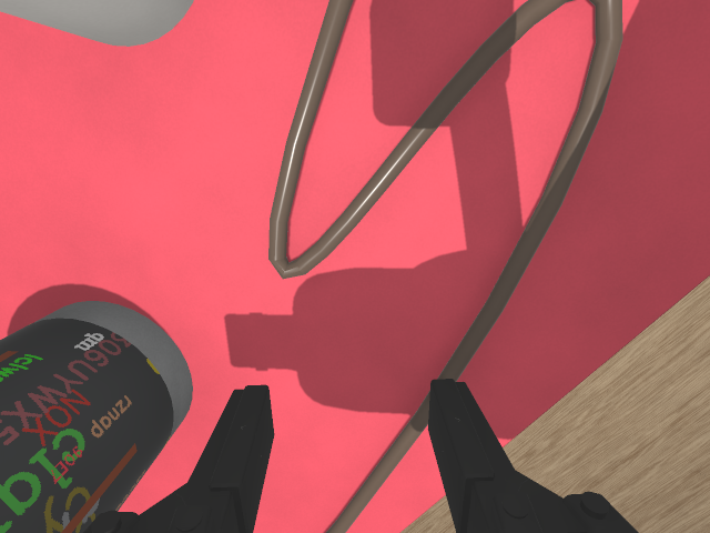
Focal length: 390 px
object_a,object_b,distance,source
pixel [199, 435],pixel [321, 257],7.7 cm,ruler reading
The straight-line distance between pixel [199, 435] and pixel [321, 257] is 7.7 cm.
